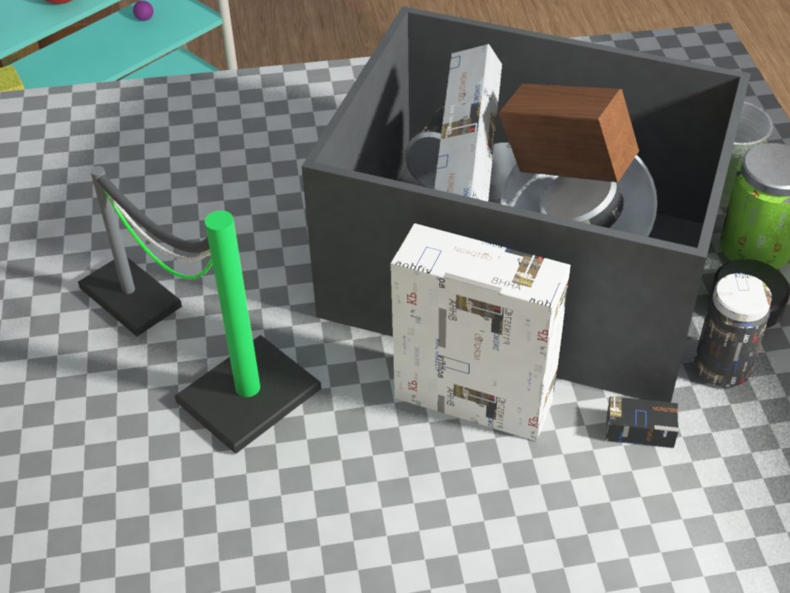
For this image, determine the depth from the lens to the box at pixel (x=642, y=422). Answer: approx. 1.184 metres
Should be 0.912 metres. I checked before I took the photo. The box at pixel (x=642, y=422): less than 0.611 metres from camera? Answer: no
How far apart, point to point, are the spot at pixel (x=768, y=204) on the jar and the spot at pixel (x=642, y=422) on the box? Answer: approx. 0.23 metres
